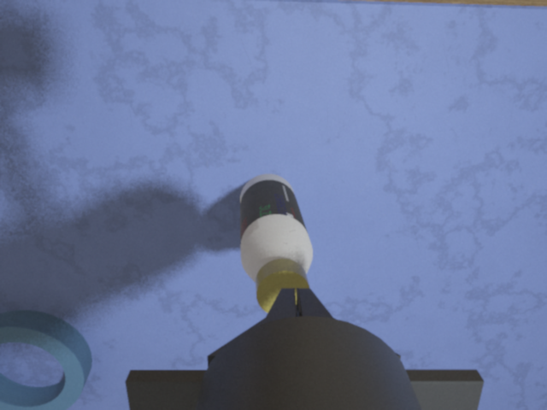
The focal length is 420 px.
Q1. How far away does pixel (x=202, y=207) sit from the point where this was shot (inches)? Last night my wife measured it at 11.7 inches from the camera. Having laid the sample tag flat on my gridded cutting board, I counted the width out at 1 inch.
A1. 11.7 inches

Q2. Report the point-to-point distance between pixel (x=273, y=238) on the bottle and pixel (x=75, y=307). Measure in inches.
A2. roughly 7.7 inches

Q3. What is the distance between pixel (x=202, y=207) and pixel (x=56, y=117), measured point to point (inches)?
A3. roughly 4.2 inches

